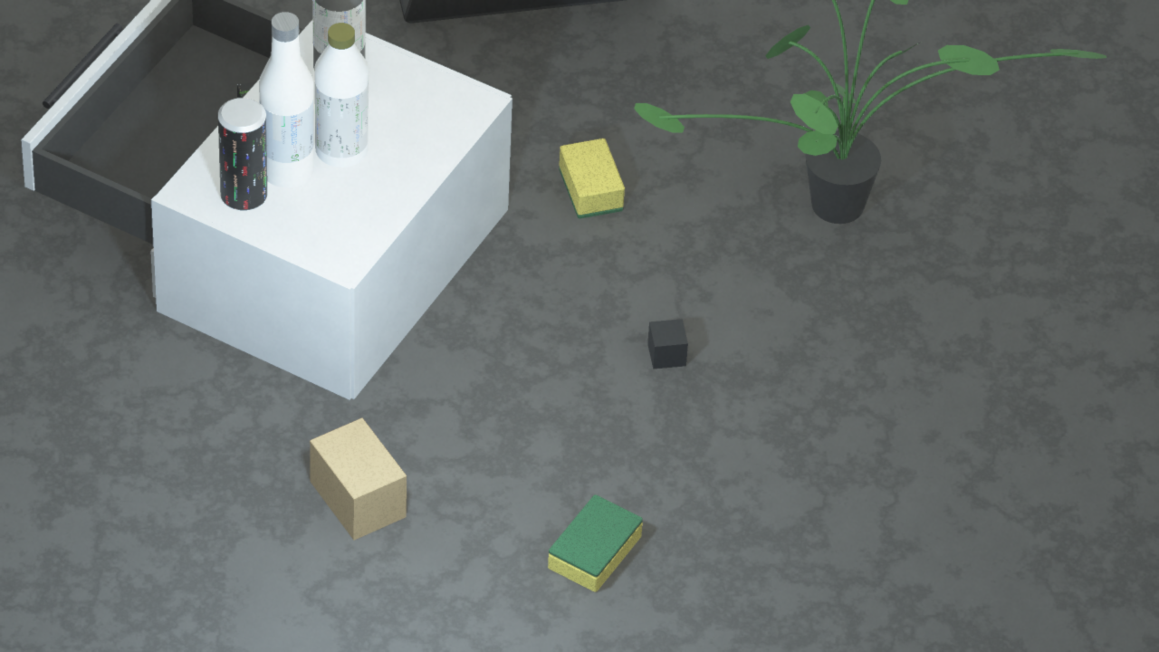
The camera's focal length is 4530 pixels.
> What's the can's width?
around 0.05 m
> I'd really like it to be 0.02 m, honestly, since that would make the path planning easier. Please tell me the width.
around 0.05 m
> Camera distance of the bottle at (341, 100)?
around 5.04 m
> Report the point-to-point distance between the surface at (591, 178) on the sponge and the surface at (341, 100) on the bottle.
around 0.41 m
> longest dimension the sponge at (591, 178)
around 0.09 m
